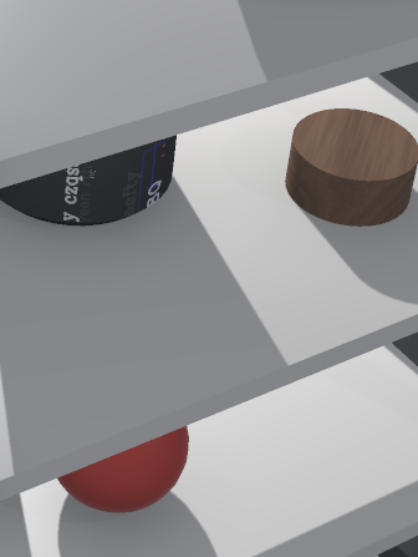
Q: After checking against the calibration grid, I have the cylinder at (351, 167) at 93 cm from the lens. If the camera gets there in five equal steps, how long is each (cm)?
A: 18.6
